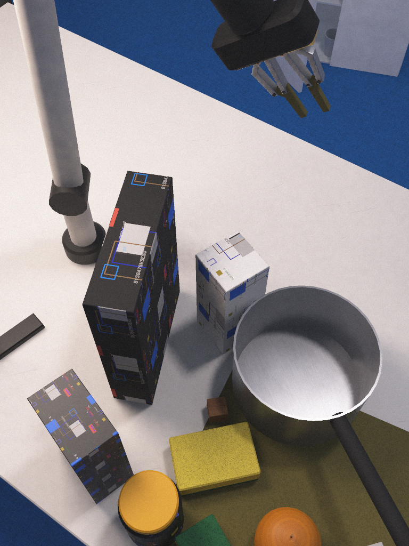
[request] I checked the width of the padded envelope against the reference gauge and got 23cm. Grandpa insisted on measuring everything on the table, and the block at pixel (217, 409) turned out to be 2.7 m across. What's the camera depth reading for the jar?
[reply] 71.5cm
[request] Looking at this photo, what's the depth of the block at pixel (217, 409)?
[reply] 87cm
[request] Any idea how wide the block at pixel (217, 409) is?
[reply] Roughly 2.7cm. The 2.7 m figure must have the wrong number or unit.
